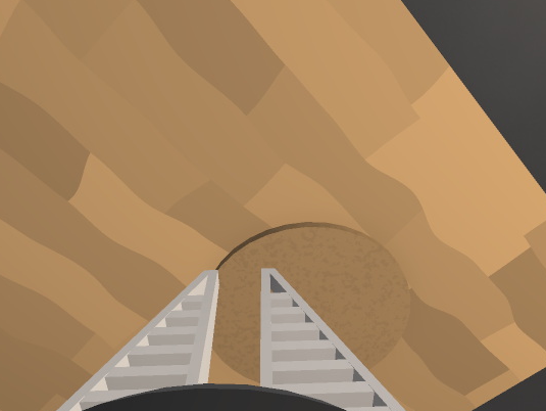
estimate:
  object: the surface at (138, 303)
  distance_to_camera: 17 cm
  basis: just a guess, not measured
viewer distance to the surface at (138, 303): 19.4 cm
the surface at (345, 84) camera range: 15.4 cm
